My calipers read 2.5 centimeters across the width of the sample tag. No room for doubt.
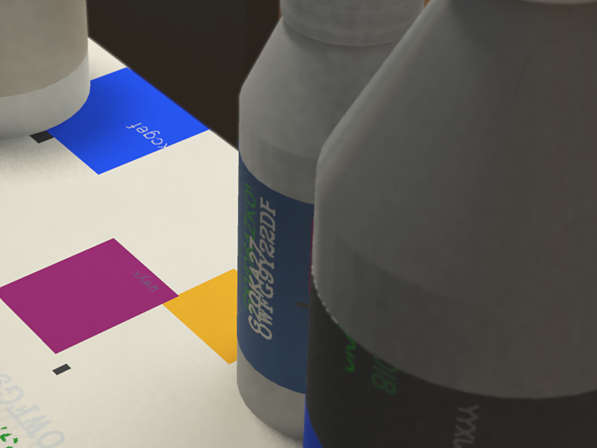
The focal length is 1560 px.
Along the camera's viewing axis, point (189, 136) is 47.3 centimeters out.
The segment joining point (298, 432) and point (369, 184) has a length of 15 centimeters.
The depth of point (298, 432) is 37 centimeters.
